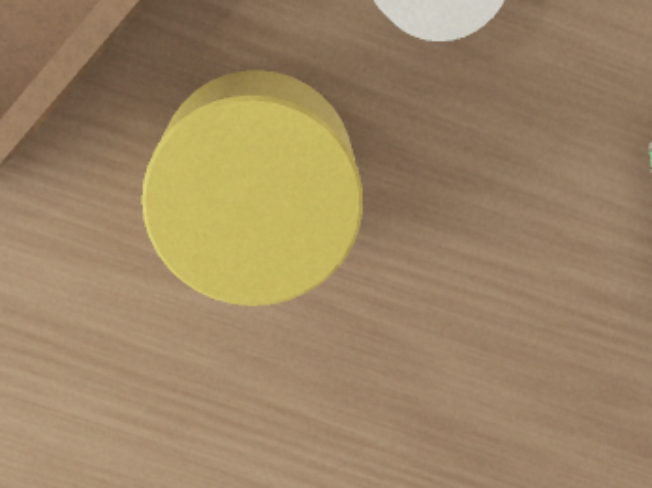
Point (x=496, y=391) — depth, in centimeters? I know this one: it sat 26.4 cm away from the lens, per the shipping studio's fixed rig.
26.4 cm
